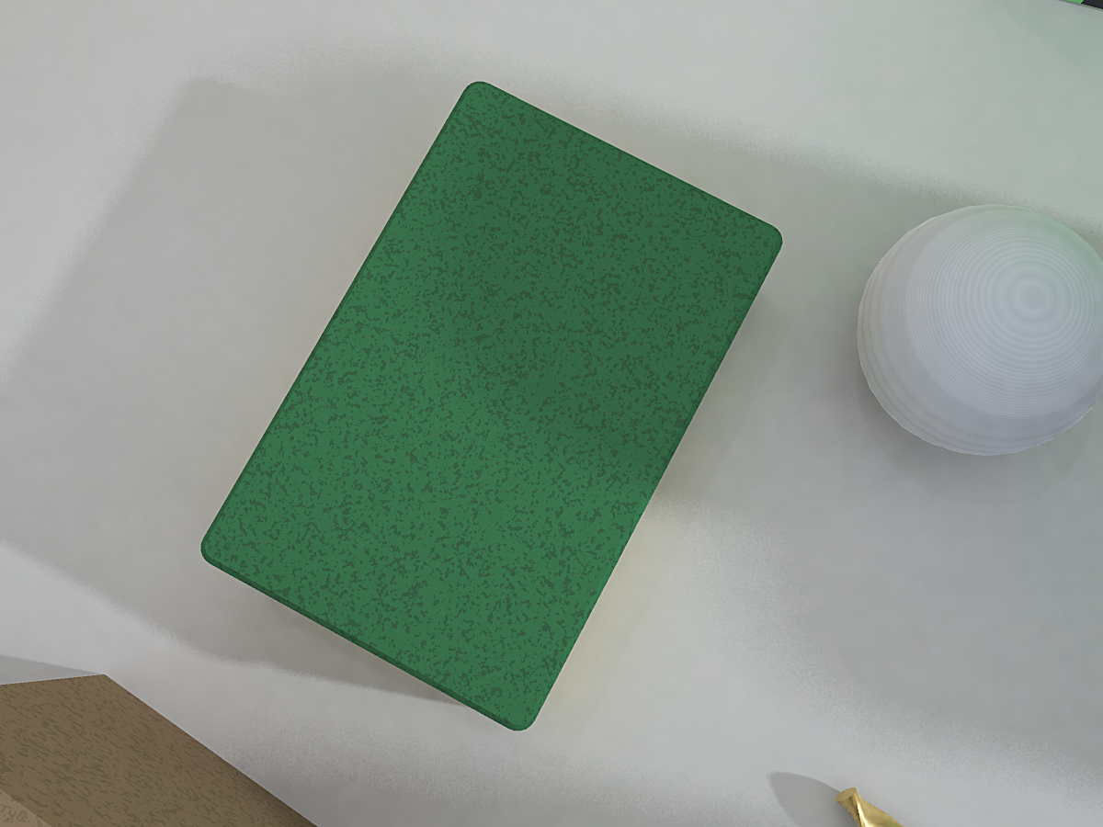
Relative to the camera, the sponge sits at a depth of 0.197 m.
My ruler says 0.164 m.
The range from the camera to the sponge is 0.164 m.
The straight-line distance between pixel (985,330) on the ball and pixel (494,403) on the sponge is 0.065 m.
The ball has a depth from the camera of 0.156 m.
